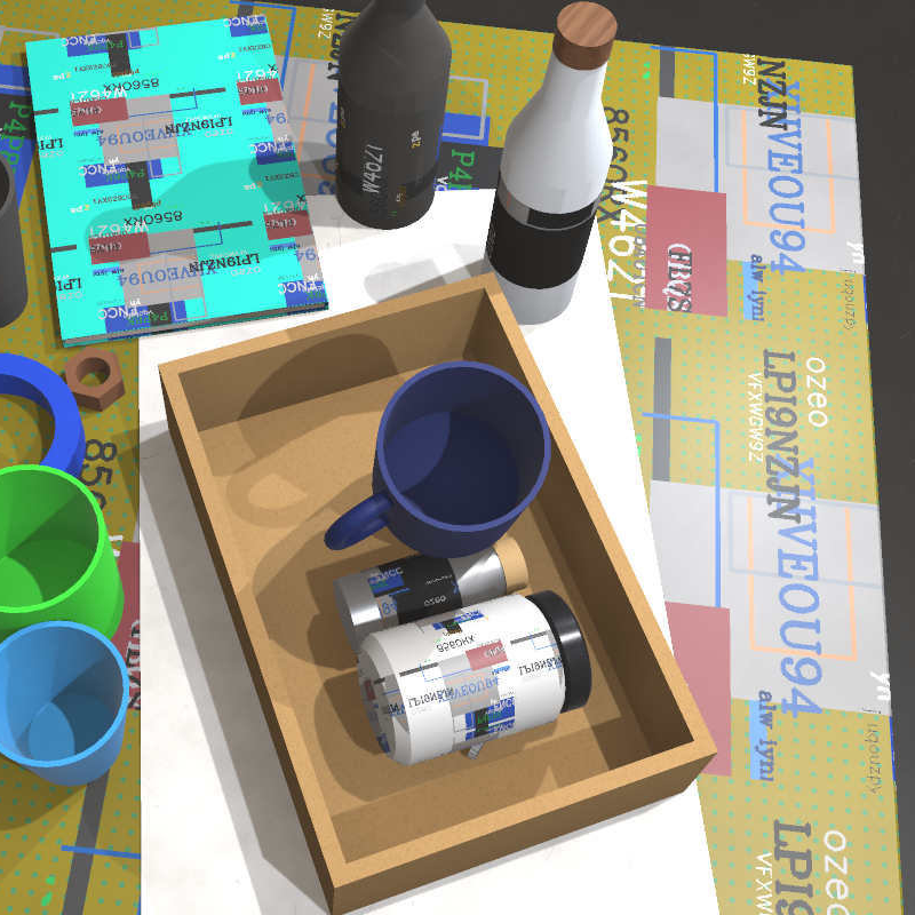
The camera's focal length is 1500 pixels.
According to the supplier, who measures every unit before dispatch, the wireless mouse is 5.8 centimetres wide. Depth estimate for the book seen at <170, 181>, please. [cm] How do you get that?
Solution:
True span ≈ 16.3 cm
Endpoints: (44, 195), (296, 159)
Apparent span = √((296 - 44)² + (195 - 159)²) = 255 px
Depth = focal length × true span / apparent span = 1500 × 16.3 / 255 = 95.9 cm
